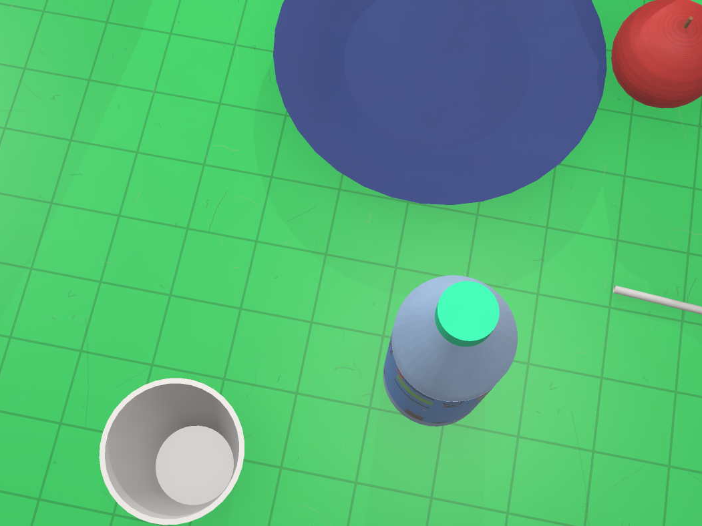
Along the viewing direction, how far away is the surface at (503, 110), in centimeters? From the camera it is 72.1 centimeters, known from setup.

72.1 centimeters.

